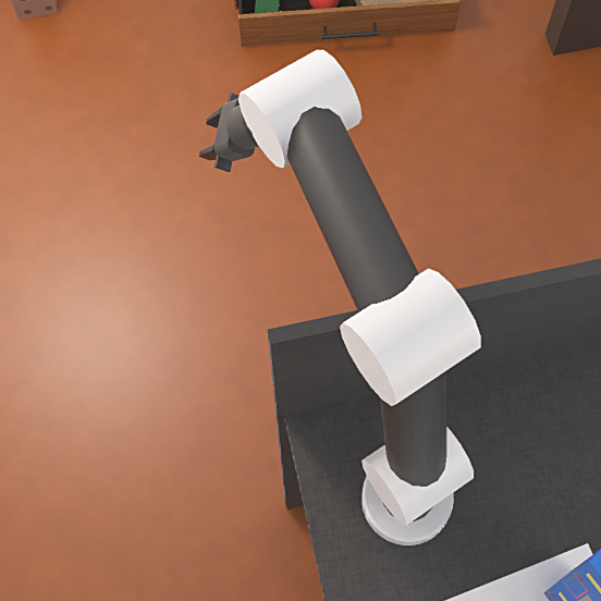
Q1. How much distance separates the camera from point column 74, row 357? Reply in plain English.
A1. I'd say 247 centimeters.

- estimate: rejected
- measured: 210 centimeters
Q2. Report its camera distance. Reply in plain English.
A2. 210 centimeters, as you mentioned.

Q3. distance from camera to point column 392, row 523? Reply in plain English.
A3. 136 centimeters.

